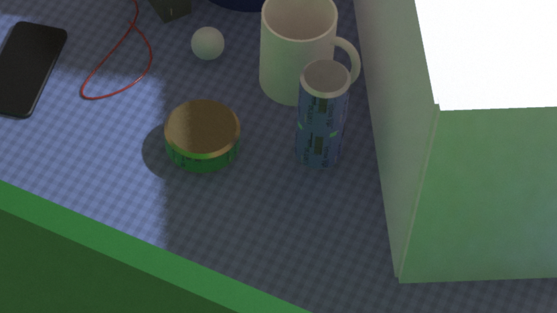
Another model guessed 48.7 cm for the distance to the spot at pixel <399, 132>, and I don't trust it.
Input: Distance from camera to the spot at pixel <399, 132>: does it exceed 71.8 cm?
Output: Yes
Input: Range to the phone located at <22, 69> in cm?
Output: 137.7 cm
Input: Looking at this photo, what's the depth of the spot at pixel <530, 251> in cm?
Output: 119.9 cm
